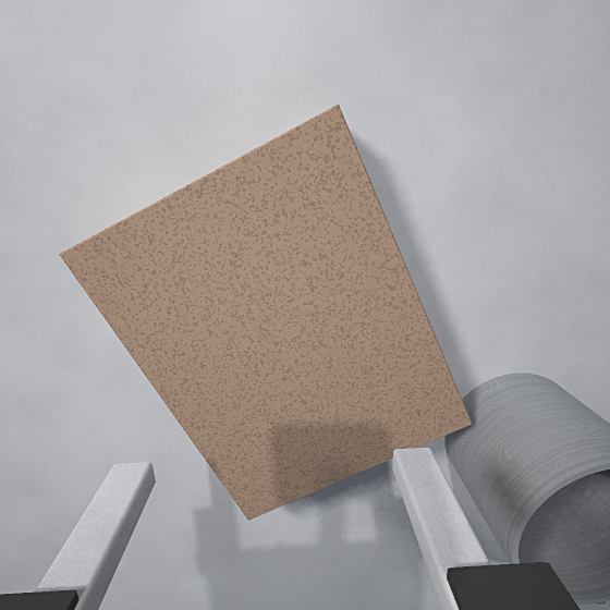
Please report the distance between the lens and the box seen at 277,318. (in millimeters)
194
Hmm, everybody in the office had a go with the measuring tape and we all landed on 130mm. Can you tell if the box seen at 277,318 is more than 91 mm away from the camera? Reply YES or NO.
YES
